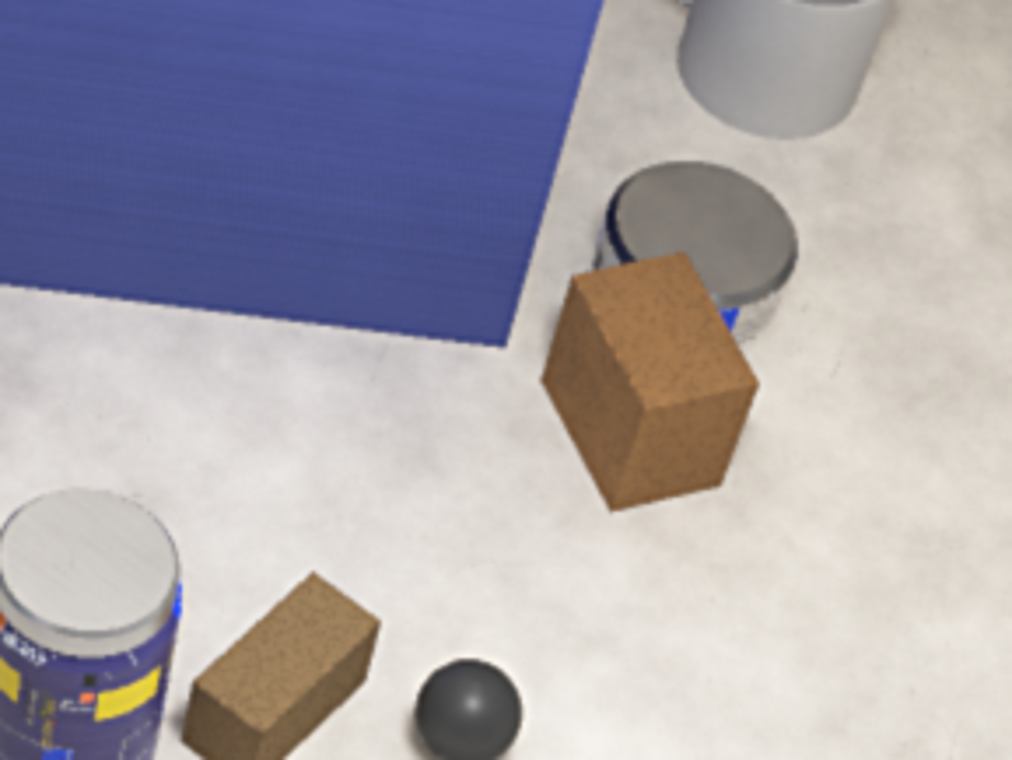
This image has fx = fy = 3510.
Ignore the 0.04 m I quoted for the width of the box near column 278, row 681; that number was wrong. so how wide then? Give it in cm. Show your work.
Depth ≈ 135.9 cm
Opposite edges: (238, 637), (320, 724)
Size in pixels = √((320 - 238)² + (724 - 637)²) = 120 px
Physical size = depth · size in pixels / focal length = 135.9 · 120 / 3510 = 4.6 cm
